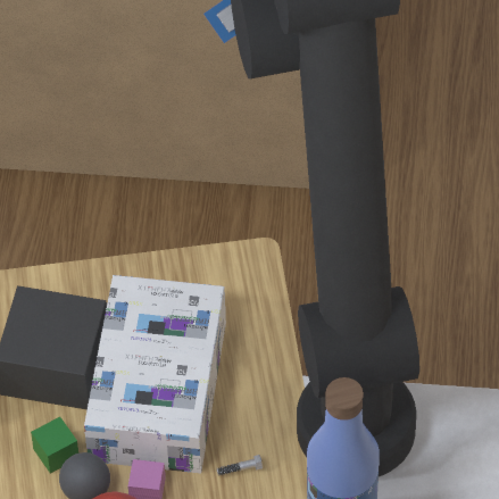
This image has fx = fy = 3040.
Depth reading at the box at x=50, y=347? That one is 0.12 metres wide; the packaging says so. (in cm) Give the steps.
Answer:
Actual span ≈ 12.0 cm, as given
Endpoints: (2, 338), (97, 355)
Span in the image = √((97 - 2)² + (355 - 338)²) = 97 px
Distance from the camera = focal length × actual span / span in the image = 3040 × 12.0 / 97 = 376.1 cm
